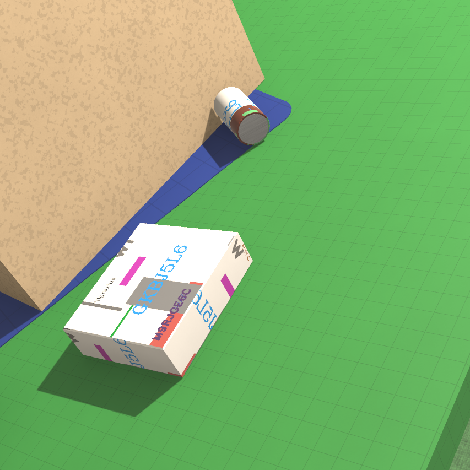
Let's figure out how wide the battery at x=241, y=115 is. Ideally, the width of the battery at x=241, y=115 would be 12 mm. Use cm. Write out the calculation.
Depth ≈ 58.4 cm
Edges: (229, 128), (253, 104)
Span in the image = √((253 - 229)² + (128 - 104)²) = 34 px
Focal length ≈ 810 px
True span = depth · span in the image / focal length = 58.4 · 34 / 810 = 2.5 cm
